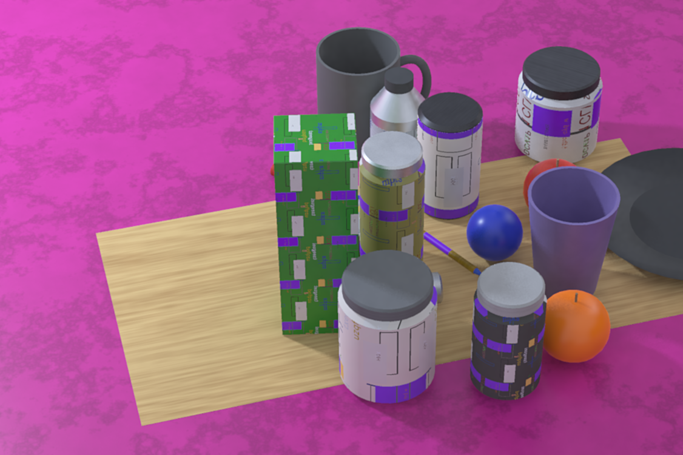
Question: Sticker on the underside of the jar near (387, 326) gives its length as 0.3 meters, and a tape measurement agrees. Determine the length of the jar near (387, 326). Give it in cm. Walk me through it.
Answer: Real size ≈ 30.0 cm (from the question)
Answer: 30.0 cm
